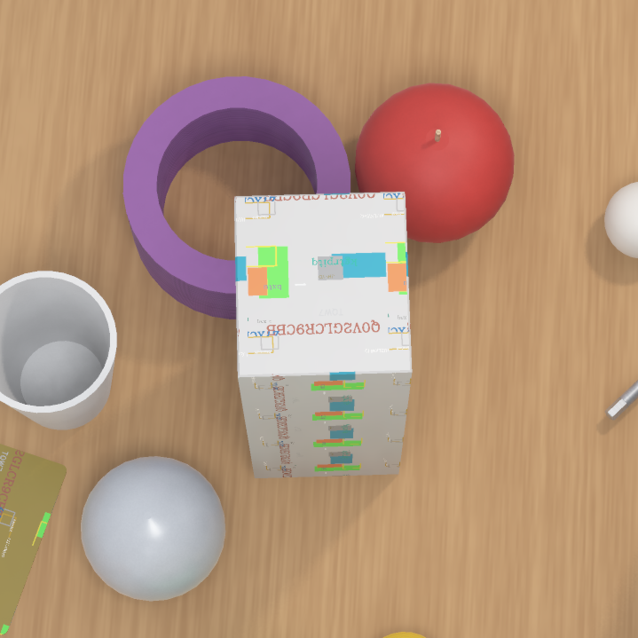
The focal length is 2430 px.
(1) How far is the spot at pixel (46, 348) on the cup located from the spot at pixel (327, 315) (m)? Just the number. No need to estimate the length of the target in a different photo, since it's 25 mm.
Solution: 0.249
